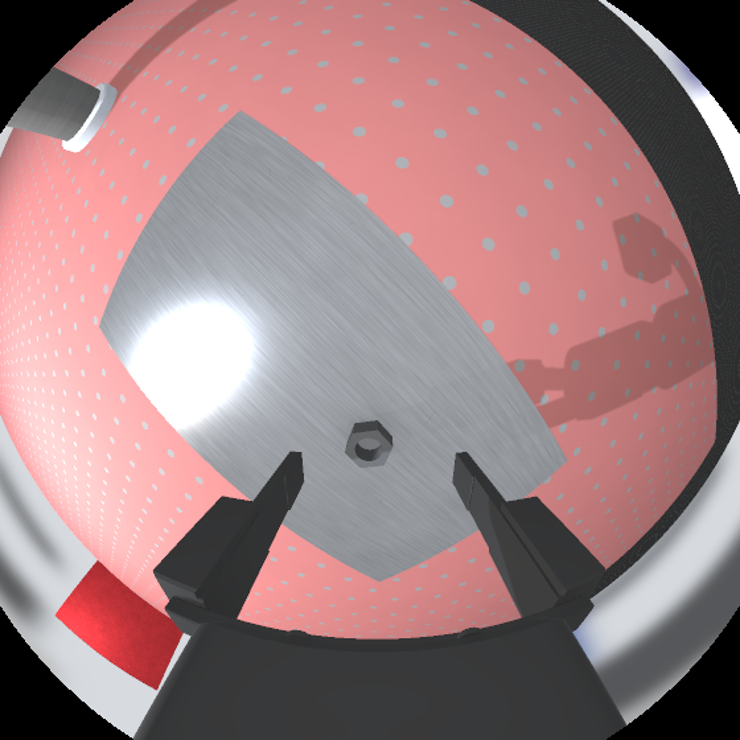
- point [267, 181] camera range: 5.1 inches
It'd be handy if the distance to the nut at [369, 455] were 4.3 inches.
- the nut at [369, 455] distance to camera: 6.6 inches
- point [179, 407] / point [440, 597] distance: 13.2 inches
